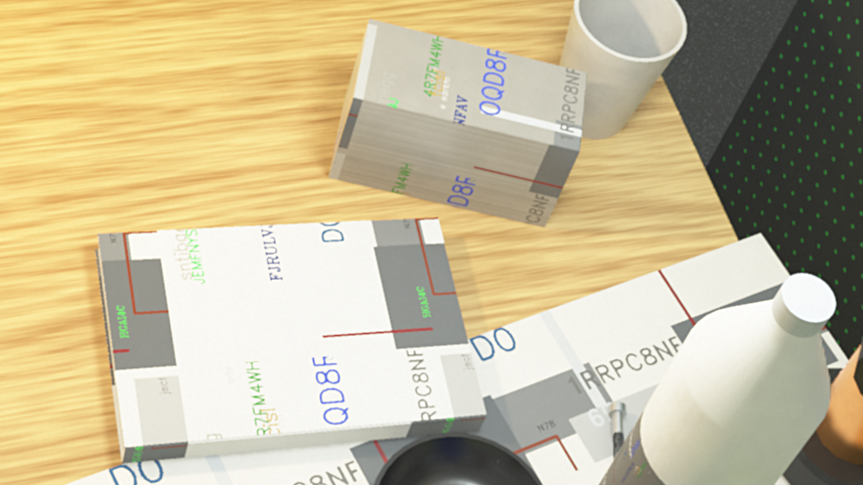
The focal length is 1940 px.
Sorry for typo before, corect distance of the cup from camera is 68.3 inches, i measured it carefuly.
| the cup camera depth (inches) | 68.3 |
